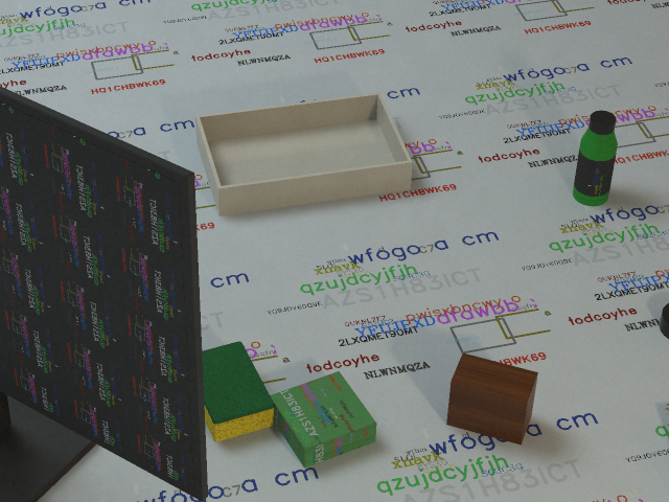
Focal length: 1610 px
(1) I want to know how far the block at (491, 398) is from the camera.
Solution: 1595 mm
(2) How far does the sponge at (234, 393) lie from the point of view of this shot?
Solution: 1623 mm
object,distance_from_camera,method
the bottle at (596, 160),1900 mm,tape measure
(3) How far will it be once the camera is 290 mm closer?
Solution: 1610 mm
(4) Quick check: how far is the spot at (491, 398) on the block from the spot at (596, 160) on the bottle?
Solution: 407 mm
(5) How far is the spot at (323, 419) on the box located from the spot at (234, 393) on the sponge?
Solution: 96 mm
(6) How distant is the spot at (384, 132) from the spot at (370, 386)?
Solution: 438 mm
